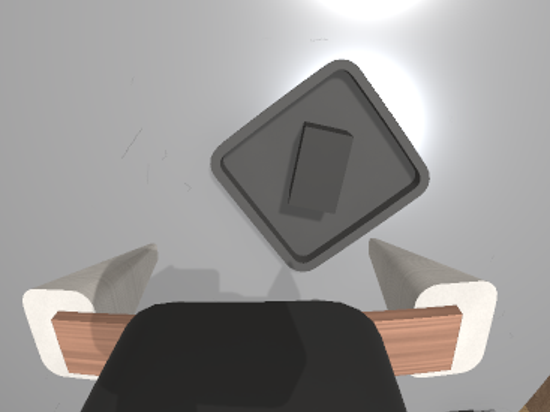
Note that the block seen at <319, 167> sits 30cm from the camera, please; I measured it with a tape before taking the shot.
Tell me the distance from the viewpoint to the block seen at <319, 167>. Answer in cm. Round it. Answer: 30cm, going by the figure you gave.
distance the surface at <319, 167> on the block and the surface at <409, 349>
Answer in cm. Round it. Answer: I get 20cm.
